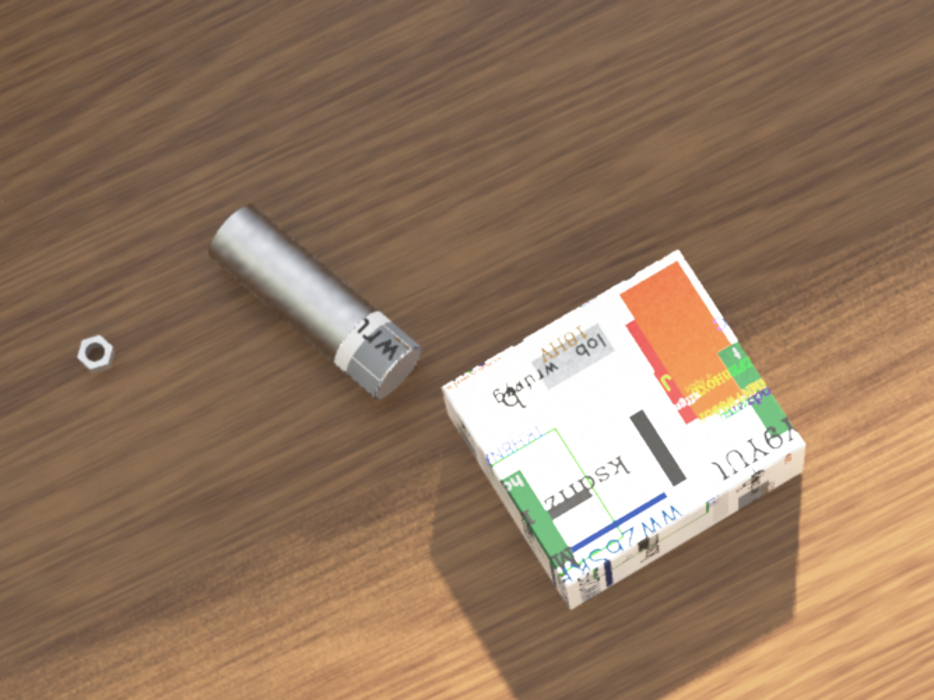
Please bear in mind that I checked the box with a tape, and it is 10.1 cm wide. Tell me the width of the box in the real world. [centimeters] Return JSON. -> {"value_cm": 10.1}
